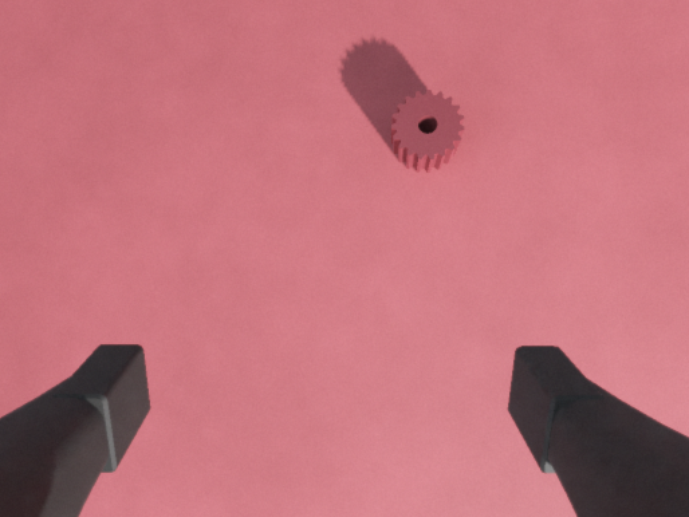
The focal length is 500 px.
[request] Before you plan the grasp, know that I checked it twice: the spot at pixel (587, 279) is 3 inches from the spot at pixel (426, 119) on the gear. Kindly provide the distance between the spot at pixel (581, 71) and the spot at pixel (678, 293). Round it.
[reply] 3 inches.
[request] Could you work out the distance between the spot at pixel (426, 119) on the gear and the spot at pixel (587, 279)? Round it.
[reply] 3 inches.
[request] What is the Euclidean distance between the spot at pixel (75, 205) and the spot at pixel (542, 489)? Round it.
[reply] 8 inches.
